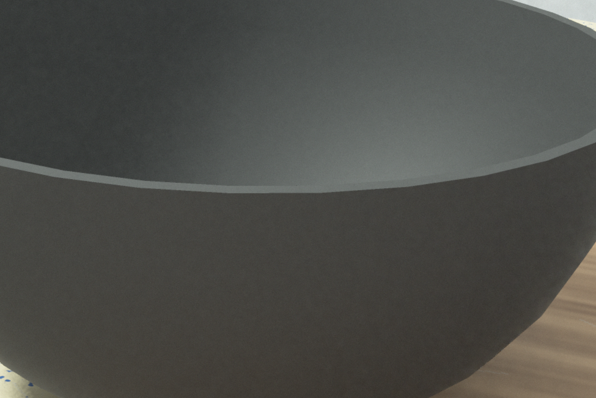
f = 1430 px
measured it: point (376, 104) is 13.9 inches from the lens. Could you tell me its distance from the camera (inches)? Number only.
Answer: 13.9
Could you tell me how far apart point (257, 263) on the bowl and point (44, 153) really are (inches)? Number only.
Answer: 5.2
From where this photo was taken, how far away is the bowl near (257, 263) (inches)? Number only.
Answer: 8.6
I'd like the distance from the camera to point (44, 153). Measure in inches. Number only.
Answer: 13.3
